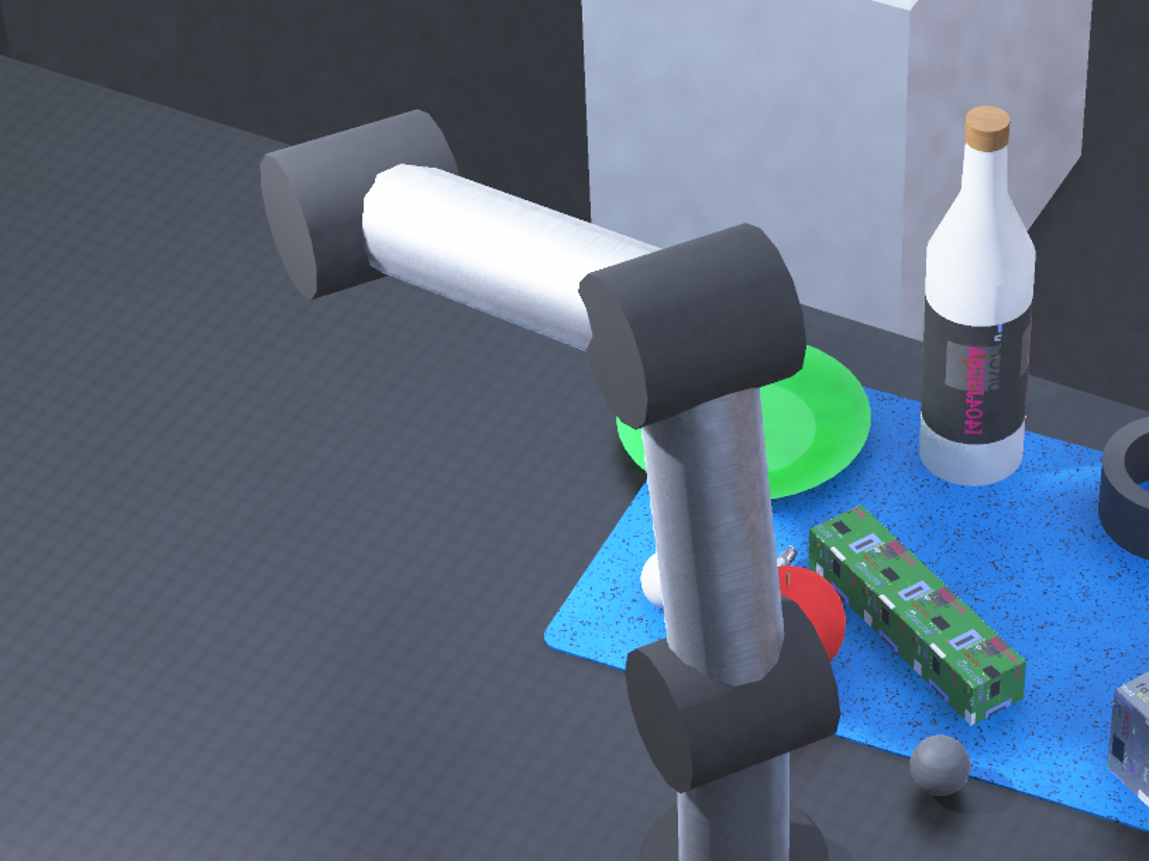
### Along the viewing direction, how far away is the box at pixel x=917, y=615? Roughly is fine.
2.3 metres.

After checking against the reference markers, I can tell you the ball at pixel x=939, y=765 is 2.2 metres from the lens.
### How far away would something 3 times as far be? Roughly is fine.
6.6 metres.

